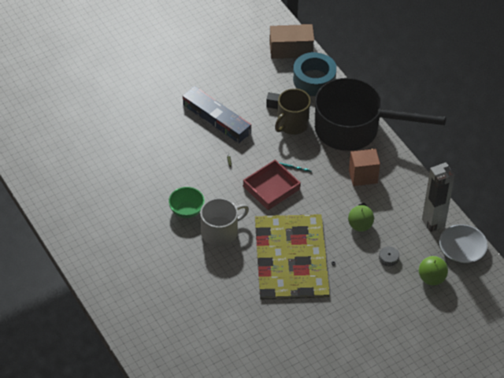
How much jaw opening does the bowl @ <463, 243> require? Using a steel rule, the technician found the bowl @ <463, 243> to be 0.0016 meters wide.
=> Roughly 0.11 meters. The 0.0016 meters figure must have the wrong number or unit.
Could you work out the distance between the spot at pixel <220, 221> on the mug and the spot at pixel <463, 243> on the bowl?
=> 0.59 meters
